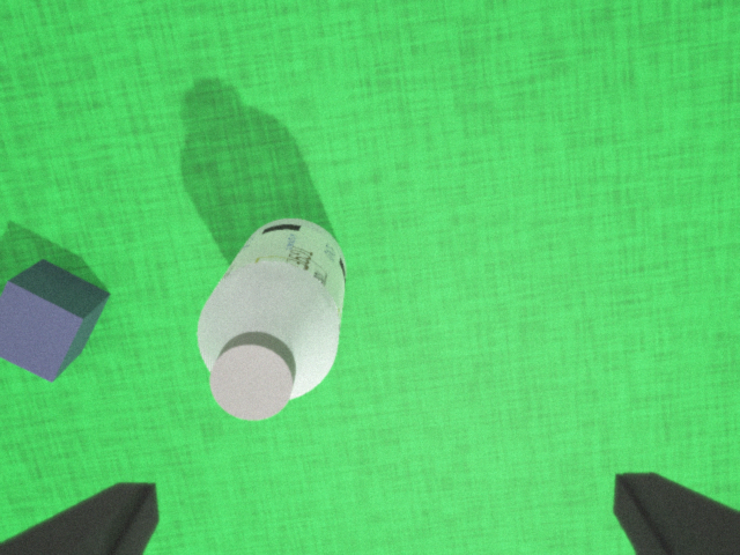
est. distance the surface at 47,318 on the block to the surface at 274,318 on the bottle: 0.15 m
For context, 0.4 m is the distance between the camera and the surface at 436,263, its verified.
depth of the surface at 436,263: 0.4 m
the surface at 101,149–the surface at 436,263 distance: 0.19 m
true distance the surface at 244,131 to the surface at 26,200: 0.12 m
